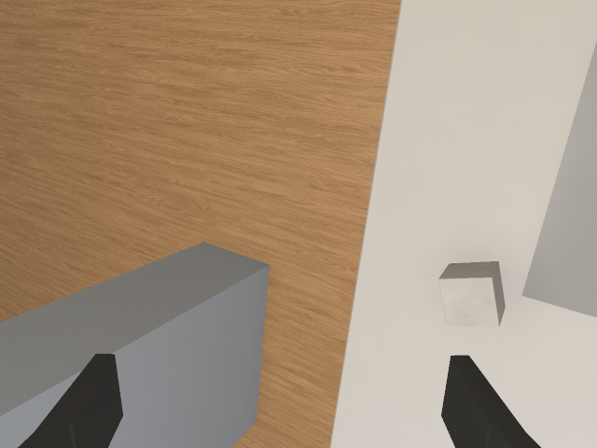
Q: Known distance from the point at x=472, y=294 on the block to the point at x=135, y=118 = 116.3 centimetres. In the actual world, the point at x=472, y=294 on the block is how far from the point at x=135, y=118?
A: 116.3 centimetres
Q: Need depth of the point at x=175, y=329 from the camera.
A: Around 85.7 centimetres
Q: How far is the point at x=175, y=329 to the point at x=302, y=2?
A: Around 71 centimetres
